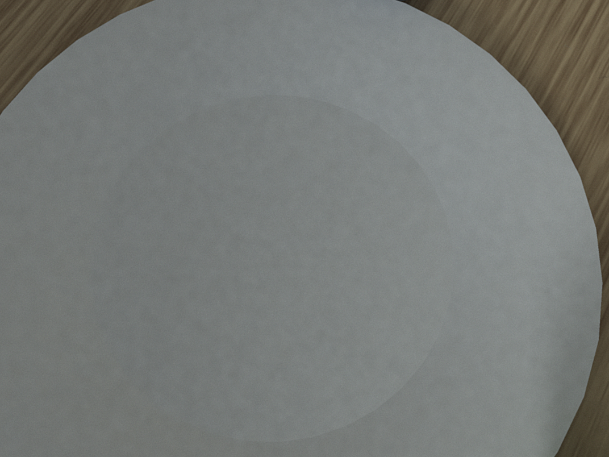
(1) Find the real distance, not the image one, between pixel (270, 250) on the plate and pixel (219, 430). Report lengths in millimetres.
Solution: about 74 millimeters
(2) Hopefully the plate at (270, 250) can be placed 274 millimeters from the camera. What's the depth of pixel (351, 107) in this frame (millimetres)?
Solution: about 301 millimeters
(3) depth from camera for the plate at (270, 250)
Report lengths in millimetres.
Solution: about 278 millimeters
